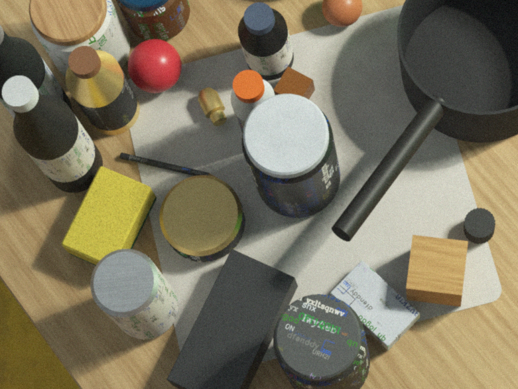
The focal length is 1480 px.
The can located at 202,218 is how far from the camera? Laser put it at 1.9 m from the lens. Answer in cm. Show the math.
Distance = 190.0 cm, as given
Answer: 190.0 cm
